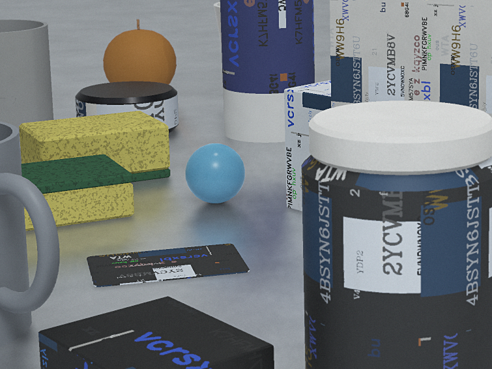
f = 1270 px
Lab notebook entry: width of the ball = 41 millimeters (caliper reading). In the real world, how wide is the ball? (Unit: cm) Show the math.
Physical size ≈ 4.1 cm (given)
So the width is 4.1 cm.
